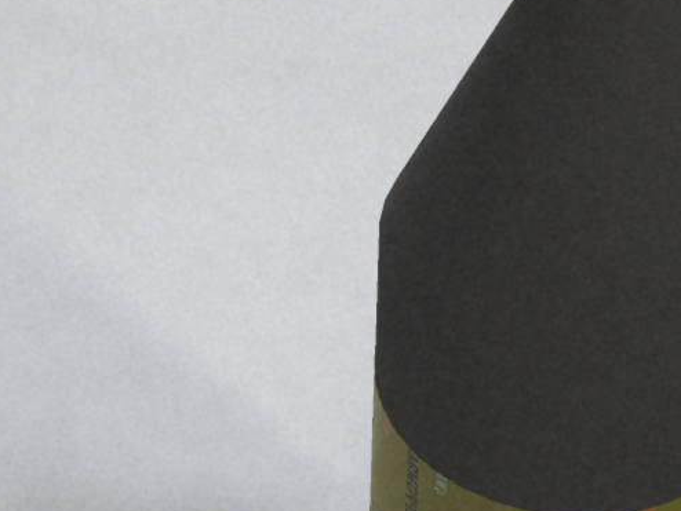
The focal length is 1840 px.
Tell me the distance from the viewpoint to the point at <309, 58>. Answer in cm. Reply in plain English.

Somewhere near 70cm.

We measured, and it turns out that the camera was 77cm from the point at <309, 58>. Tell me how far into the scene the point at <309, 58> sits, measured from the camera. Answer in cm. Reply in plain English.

The camera is 77cm from the point at <309, 58>.

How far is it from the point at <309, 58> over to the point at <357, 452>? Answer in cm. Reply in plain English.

I get 22cm.

